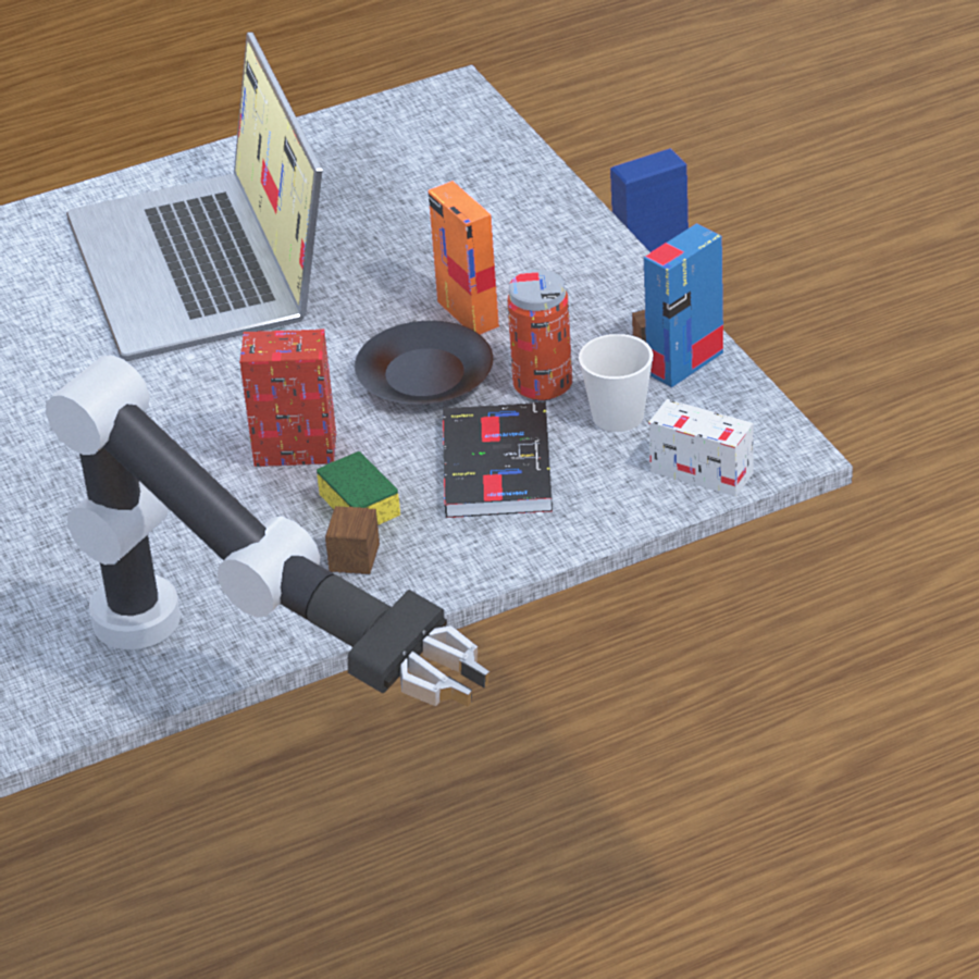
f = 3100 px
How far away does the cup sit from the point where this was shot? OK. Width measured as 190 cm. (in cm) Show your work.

190 cm can't be right, so I'll go by the picture.
Physical size ≈ 7.3 cm
Edges: (585, 382), (647, 382)
Apparent size = 647 - 585 = 62 px
Depth = focal length · physical size / apparent size = 3100 · 7.3 / 62 = 365.0 cm
